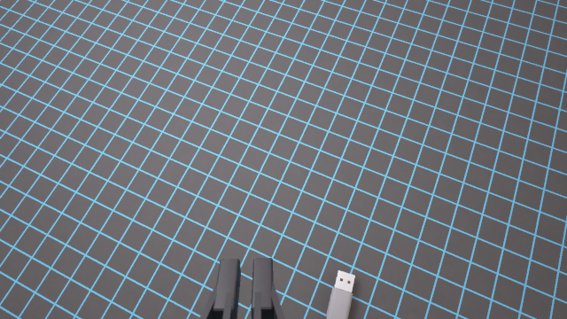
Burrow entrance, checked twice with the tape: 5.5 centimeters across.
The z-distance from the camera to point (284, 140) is 27.3 centimeters.
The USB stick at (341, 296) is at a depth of 22 centimeters.
